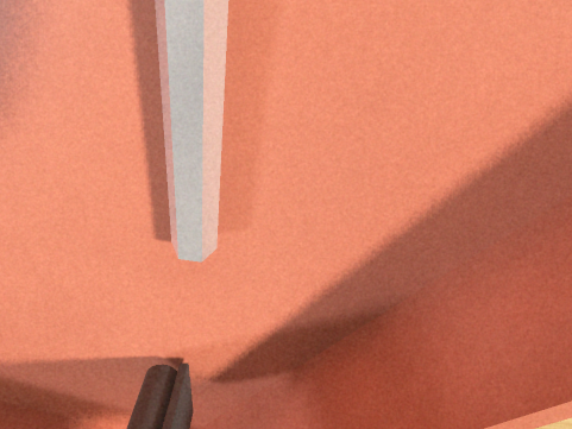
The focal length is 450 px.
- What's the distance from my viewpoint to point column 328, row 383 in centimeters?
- 10.4 centimetres
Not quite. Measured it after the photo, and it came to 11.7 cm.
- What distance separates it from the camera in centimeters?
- 11.7 centimetres
